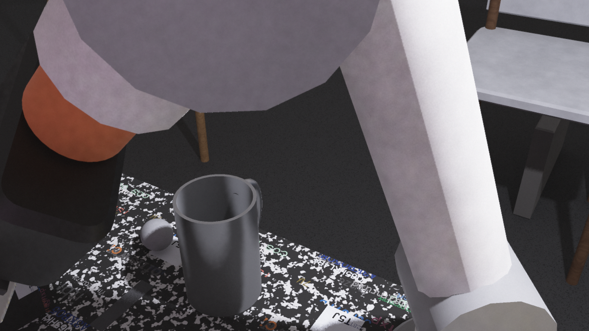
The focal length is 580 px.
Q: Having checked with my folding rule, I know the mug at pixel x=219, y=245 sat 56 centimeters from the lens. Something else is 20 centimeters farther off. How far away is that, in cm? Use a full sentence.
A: That would be 76 centimeters.
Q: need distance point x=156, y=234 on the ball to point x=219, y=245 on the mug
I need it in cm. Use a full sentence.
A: Measured point to point, point x=156, y=234 on the ball and point x=219, y=245 on the mug are 14.9 centimeters apart.
